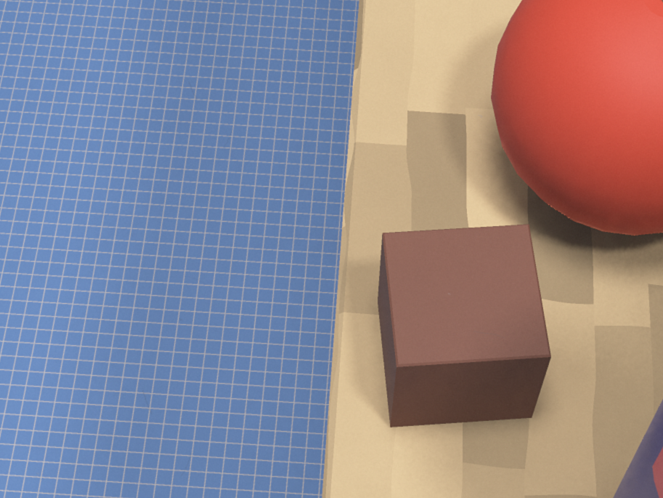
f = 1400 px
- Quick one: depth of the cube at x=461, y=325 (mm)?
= 306
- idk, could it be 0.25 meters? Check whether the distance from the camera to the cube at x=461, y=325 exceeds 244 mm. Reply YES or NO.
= YES
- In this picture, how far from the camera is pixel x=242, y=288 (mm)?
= 1308
